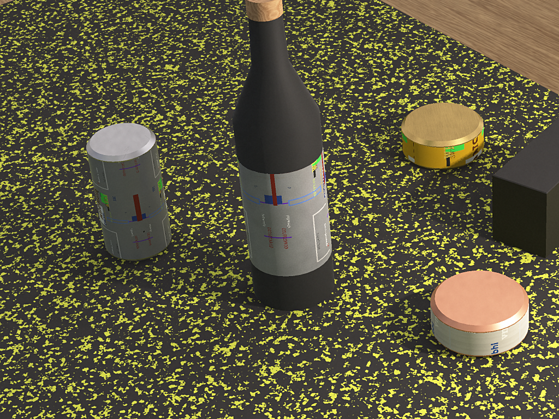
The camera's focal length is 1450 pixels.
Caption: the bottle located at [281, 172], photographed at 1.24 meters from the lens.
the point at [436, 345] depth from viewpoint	1.27 meters
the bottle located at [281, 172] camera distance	1.24 meters
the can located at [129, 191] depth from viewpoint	1.36 meters
